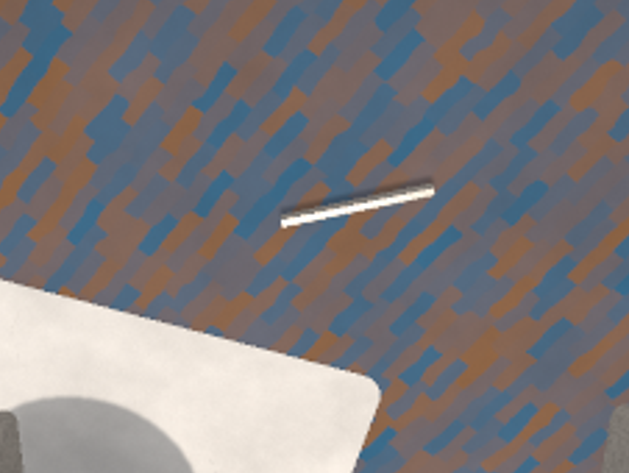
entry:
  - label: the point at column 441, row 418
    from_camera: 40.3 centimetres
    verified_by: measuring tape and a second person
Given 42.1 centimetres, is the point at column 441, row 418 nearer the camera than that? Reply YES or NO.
YES
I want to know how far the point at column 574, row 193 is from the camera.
~35.5 centimetres
